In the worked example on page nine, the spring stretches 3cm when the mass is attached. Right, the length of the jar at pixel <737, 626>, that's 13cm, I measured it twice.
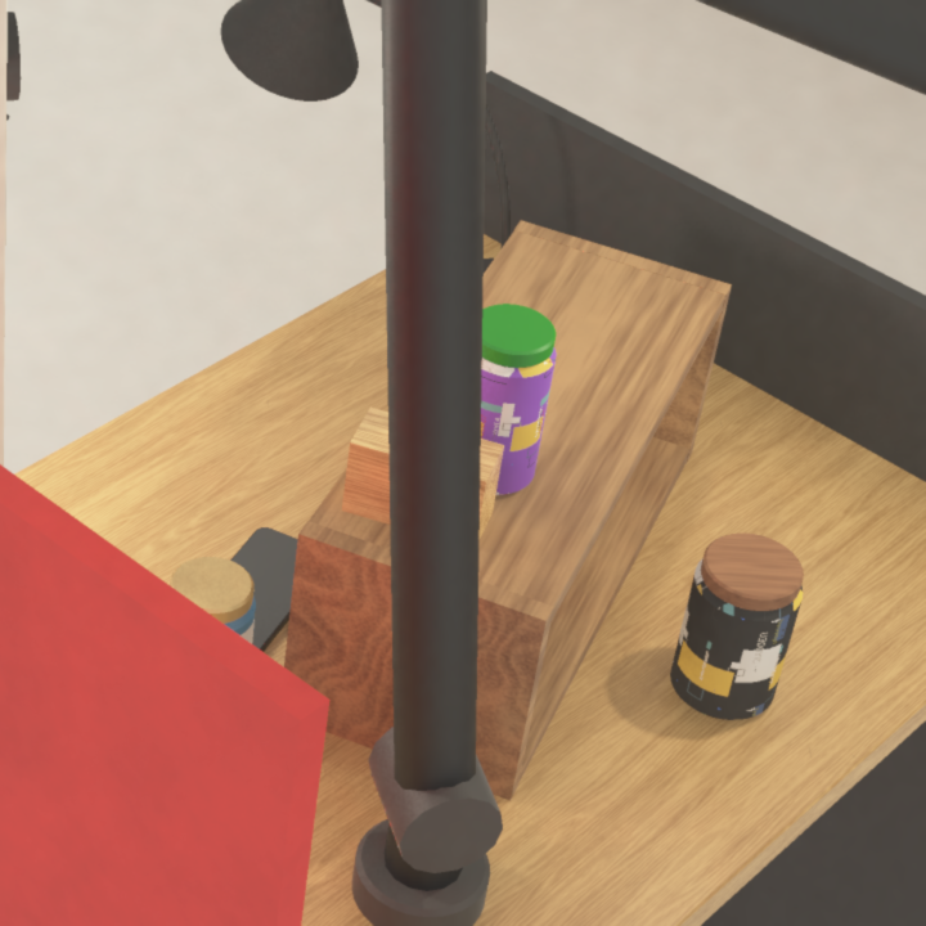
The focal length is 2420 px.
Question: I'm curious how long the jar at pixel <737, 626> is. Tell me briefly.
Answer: Based on your figure, 13cm.

